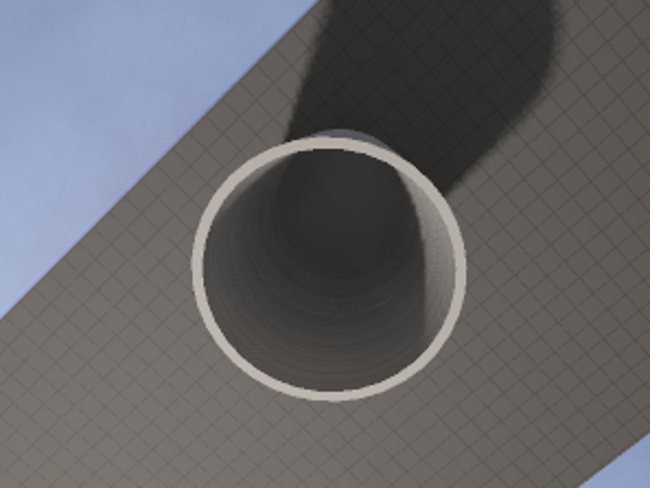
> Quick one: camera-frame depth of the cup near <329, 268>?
roughly 36.4 cm
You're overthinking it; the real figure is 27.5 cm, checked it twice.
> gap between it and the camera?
27.5 cm
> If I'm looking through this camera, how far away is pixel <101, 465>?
roughly 29.9 cm
